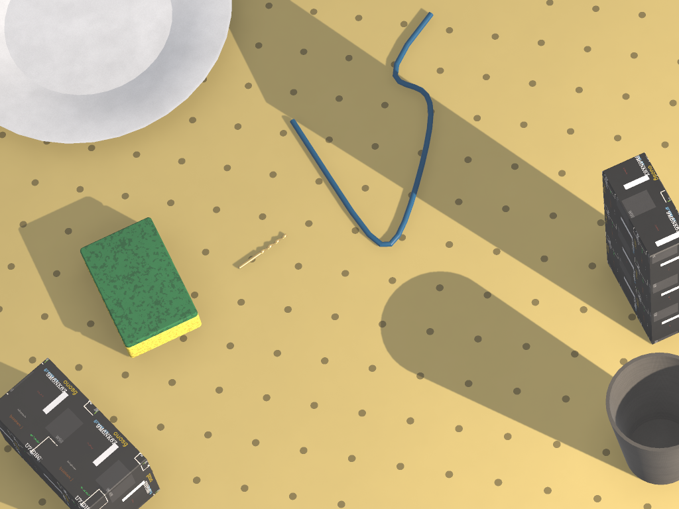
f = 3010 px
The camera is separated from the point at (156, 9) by 274 cm.
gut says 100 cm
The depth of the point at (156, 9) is 274 cm.
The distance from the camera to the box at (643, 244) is 240 cm.
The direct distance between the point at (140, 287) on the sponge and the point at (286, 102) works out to 23 cm.
